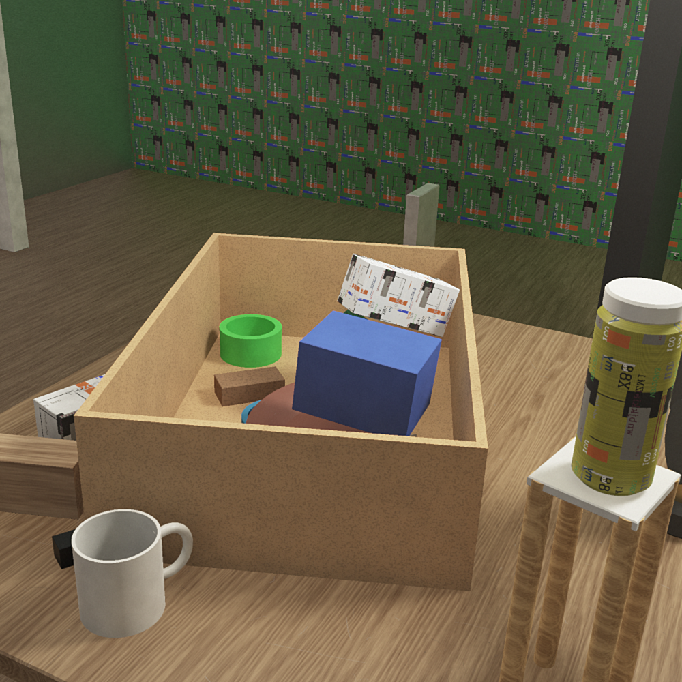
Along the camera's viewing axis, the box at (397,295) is 115 centimetres out.
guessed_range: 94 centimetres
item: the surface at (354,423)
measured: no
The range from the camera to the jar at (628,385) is 59 centimetres.
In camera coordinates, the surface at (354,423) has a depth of 96 centimetres.
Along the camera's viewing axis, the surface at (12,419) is 117 centimetres out.
